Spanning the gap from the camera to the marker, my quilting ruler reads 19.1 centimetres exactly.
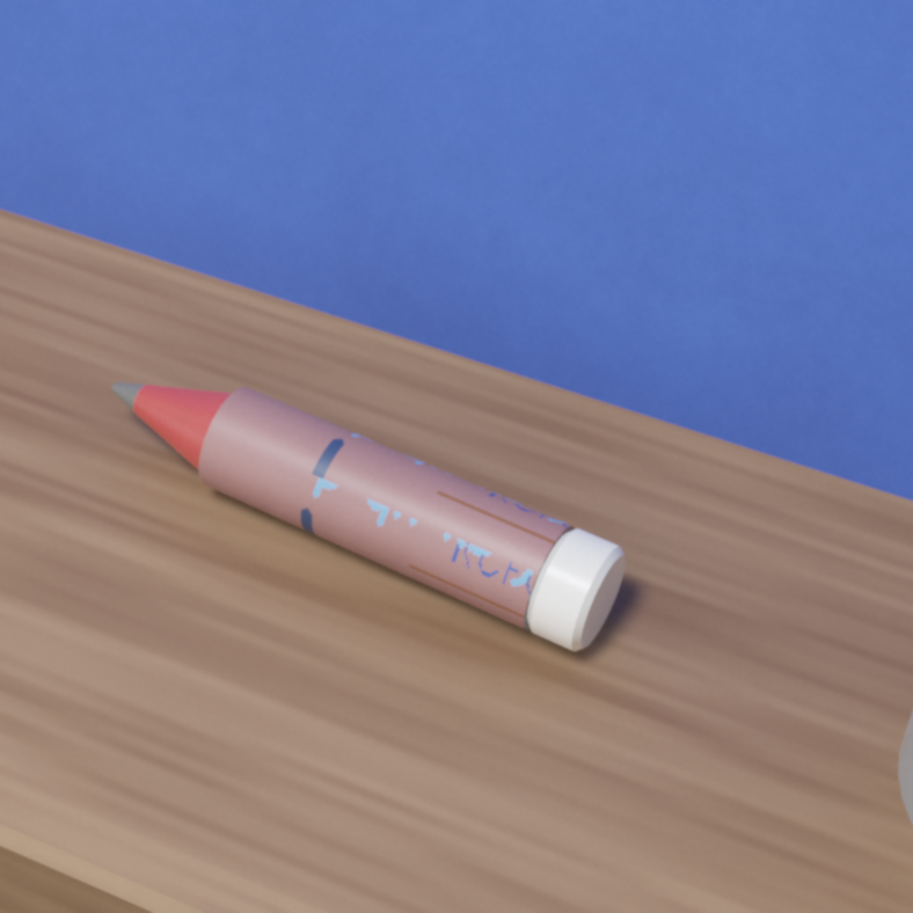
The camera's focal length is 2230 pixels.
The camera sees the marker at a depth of 19.1 centimetres.
